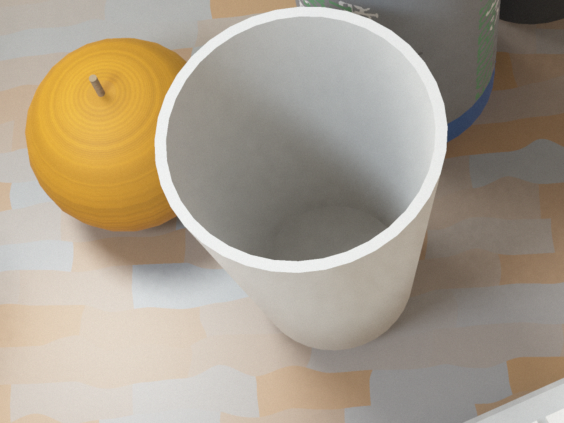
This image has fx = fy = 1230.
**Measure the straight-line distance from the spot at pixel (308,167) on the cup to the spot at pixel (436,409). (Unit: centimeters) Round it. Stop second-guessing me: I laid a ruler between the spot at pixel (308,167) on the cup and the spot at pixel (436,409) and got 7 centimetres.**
It comes to 7 centimetres.

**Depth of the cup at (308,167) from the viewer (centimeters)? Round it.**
That's 32 centimetres.

